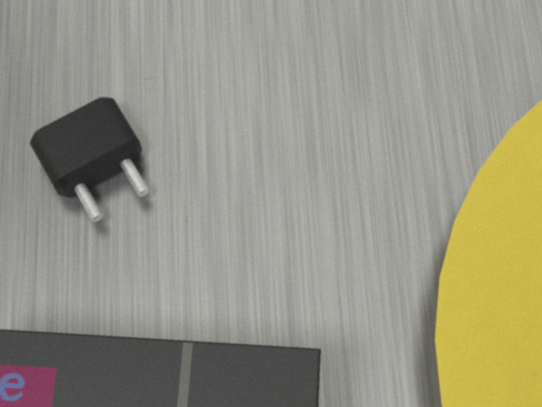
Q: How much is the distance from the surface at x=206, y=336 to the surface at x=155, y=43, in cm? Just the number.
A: 12
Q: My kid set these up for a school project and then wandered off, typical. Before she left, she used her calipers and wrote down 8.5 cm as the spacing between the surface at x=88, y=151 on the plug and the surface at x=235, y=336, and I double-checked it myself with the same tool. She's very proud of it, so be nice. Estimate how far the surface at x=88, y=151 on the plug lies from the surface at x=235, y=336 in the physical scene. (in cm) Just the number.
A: 8.5
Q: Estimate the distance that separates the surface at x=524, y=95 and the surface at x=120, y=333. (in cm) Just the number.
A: 17.8
